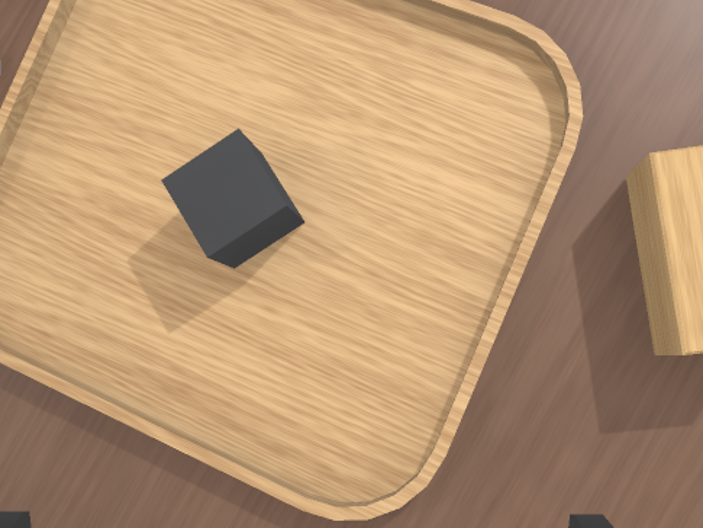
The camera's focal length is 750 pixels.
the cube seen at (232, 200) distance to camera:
36.7cm
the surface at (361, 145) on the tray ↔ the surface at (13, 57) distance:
21.8cm
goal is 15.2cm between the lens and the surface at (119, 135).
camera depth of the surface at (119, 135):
43cm
